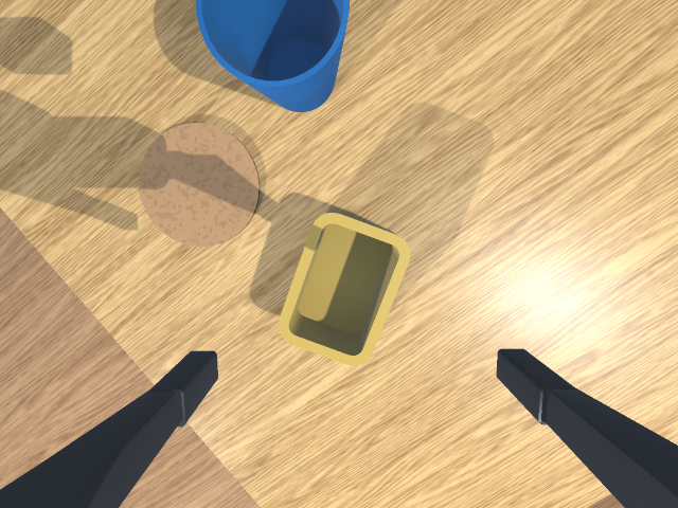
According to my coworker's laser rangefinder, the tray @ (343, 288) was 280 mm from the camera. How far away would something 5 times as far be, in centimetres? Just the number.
140
